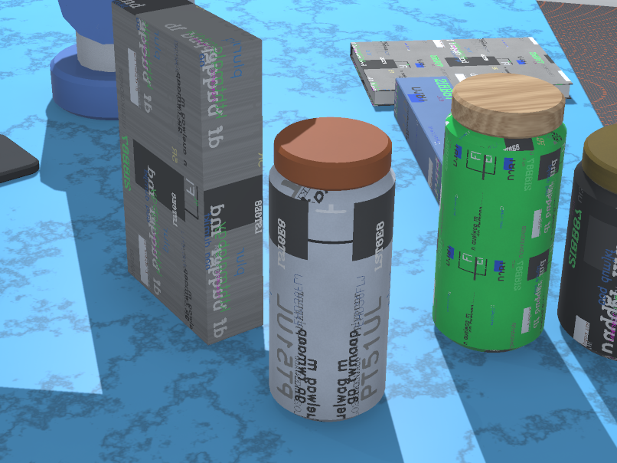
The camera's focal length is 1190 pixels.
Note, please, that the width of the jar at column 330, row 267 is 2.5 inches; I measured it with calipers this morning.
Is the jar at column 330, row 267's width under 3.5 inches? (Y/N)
Y
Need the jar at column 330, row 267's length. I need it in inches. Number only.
6.4
